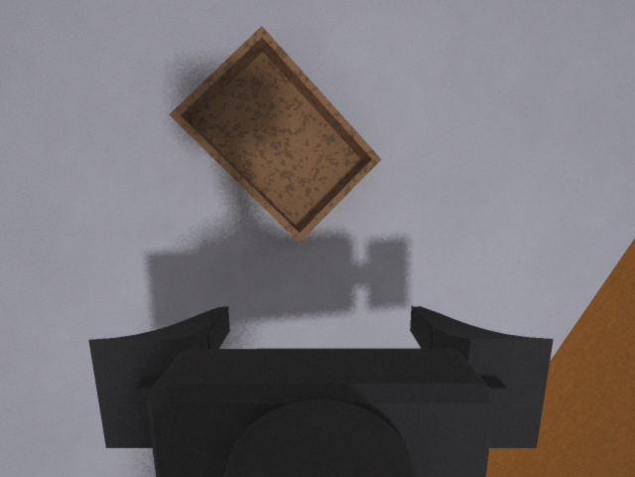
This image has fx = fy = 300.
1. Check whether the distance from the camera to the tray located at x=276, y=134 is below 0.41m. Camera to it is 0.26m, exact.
yes
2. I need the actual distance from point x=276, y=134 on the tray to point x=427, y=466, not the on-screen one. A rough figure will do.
0.24m
